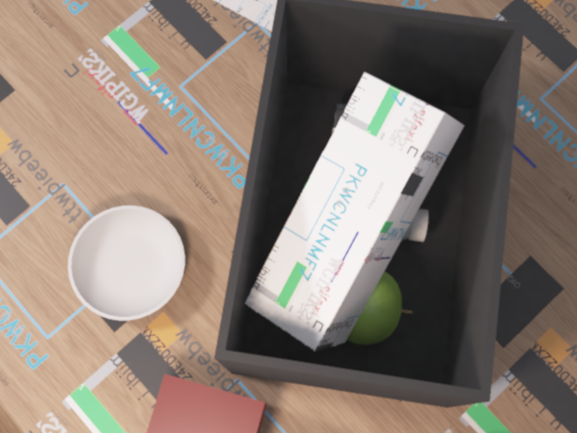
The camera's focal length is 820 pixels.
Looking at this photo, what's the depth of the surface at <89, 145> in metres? about 0.817m
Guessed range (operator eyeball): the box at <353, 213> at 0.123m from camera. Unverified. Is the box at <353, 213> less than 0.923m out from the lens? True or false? true
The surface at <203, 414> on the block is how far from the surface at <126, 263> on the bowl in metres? about 0.173m
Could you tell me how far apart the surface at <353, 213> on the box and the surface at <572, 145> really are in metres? about 0.302m
